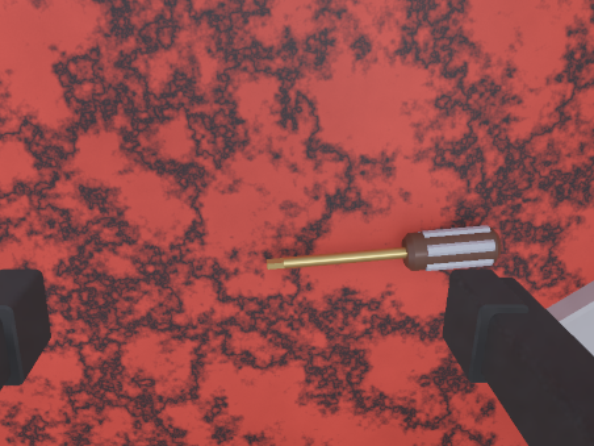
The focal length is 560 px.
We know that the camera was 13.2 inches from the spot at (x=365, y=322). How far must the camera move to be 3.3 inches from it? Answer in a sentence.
That would be 9.9 inches.
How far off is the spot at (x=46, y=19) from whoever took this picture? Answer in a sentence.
The camera sees the spot at (x=46, y=19) at a depth of 10.4 inches.
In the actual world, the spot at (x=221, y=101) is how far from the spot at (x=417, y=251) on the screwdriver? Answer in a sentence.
In the real scene, the spot at (x=417, y=251) on the screwdriver and the spot at (x=221, y=101) are separated by 5 inches, point to point.
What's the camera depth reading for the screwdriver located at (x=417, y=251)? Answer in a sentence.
Measured from the camera, the screwdriver located at (x=417, y=251) is 11.8 inches away.
